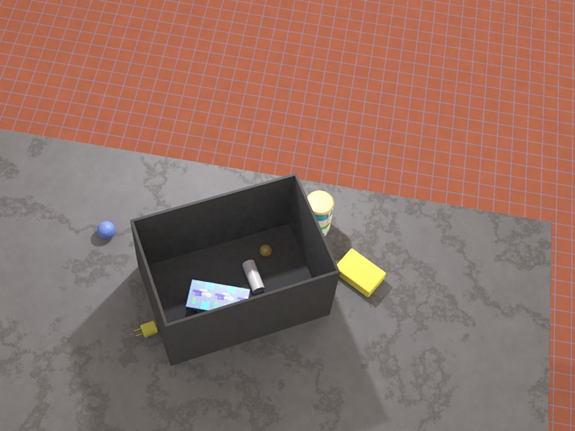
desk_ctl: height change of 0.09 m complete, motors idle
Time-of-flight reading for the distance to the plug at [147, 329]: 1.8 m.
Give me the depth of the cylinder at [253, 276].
Approx. 1.86 m.
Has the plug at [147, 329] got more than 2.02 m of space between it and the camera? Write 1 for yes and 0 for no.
0
